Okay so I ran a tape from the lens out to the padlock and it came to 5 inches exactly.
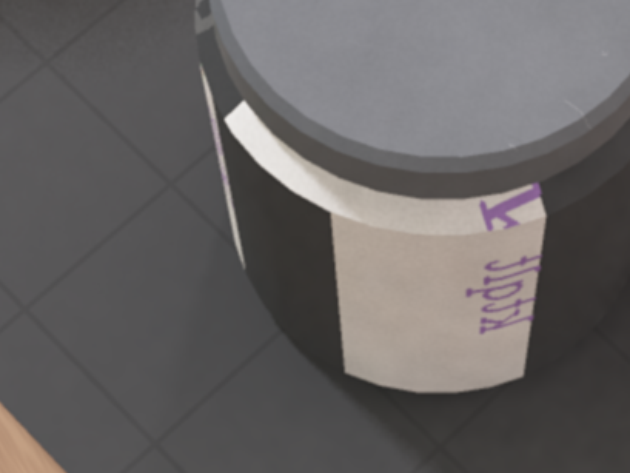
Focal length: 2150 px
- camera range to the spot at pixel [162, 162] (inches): 19
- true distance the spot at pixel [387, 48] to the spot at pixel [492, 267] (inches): 2
